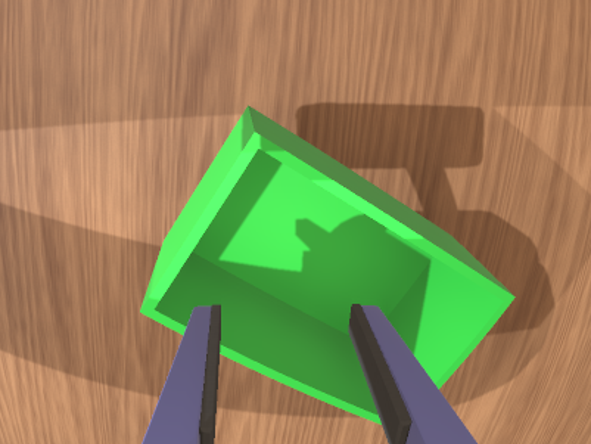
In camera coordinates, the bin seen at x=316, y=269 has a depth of 0.214 m.
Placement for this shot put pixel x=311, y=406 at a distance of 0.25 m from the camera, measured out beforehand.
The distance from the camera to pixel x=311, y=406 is 0.25 m.
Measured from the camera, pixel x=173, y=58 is 0.182 m away.
